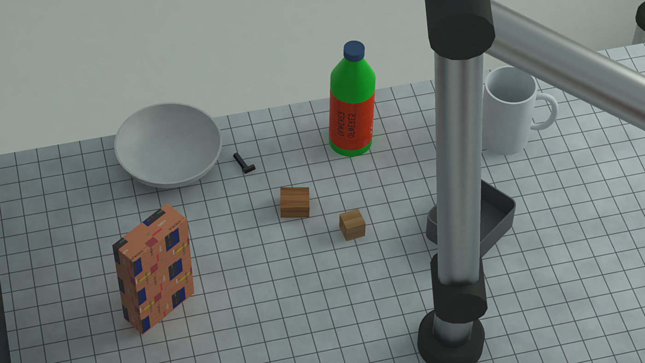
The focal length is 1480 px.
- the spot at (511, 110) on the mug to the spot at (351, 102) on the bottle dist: 0.23 m.
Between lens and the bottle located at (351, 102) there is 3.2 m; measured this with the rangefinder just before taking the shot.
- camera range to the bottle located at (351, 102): 3.2 m.
